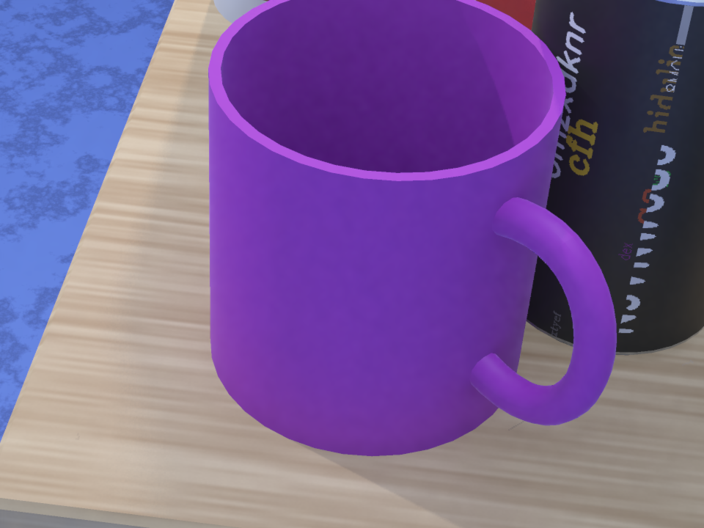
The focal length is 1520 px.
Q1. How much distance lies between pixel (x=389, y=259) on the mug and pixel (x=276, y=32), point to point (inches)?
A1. I'd say 3.2in.

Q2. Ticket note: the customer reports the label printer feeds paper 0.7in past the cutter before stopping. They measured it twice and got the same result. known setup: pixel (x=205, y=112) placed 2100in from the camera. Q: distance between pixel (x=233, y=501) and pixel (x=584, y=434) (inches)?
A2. Straight line: 3.8in.

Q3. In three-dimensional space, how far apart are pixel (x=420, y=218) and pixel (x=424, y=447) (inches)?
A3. roughly 3.1in

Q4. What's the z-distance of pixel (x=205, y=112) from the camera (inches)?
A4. Roughly 20.3in. The 2100in figure must have the wrong number or unit.

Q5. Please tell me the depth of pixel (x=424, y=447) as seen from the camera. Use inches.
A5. It's 15.9in away.

